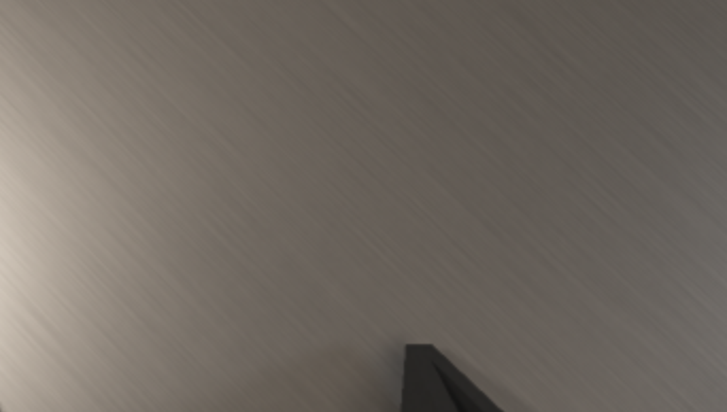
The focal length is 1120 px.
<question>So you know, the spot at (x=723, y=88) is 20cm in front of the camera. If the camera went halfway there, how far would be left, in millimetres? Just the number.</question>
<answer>100</answer>
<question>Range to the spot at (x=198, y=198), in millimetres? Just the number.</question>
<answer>186</answer>
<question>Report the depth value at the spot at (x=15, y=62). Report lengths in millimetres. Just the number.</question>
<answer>184</answer>
